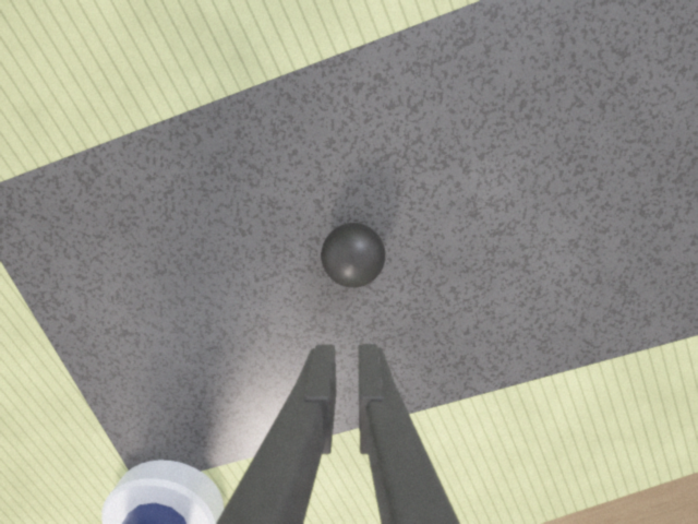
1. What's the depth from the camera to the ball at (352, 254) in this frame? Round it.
roughly 19 cm
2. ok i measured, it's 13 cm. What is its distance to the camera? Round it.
13 cm
